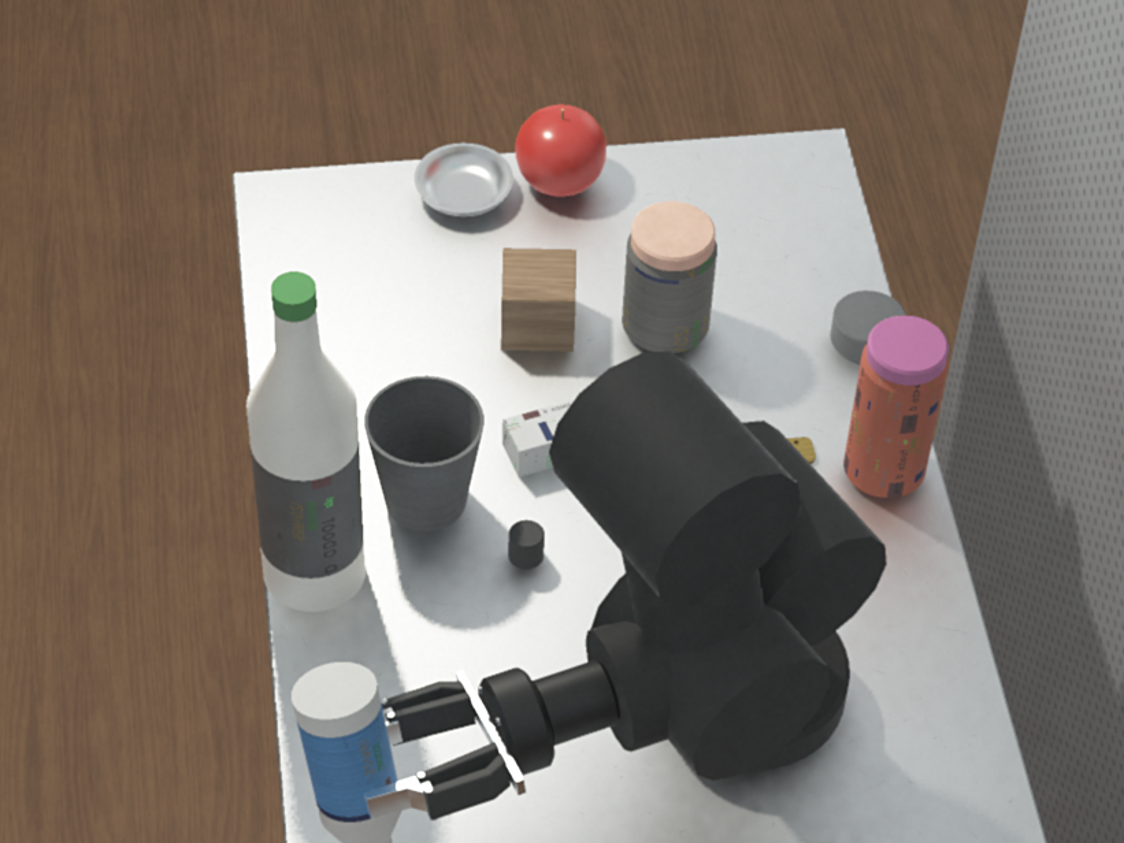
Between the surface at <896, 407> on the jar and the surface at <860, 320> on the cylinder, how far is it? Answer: 0.18 meters
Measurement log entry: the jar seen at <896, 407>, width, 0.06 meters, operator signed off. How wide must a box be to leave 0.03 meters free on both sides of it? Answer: 0.12 meters
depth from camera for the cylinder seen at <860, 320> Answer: 2.06 meters
